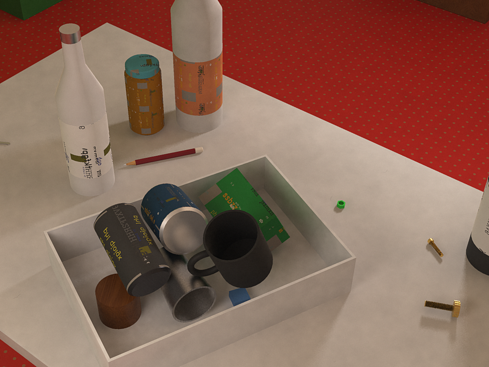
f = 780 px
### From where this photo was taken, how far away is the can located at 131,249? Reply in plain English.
1.059 meters, roughly.

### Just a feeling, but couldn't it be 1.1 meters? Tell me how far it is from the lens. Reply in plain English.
That's 1.059 meters.

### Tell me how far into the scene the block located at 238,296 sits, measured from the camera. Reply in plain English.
It's 1.139 meters away.

